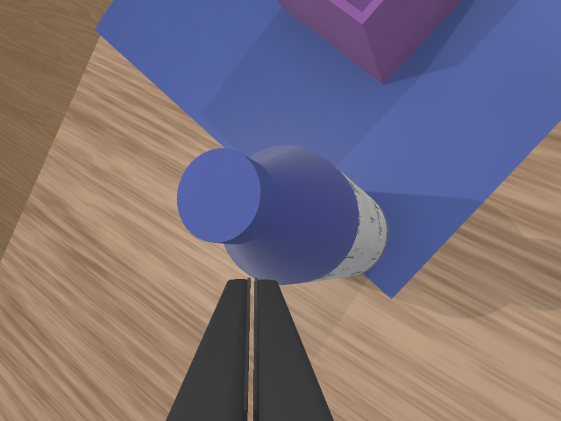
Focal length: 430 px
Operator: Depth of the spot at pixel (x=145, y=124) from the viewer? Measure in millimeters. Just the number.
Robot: 380
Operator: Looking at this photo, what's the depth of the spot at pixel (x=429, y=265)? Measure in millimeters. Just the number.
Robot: 283
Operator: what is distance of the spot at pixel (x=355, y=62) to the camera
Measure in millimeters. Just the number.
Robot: 314
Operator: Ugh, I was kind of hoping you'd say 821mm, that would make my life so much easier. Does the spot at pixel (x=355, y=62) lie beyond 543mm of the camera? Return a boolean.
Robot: False
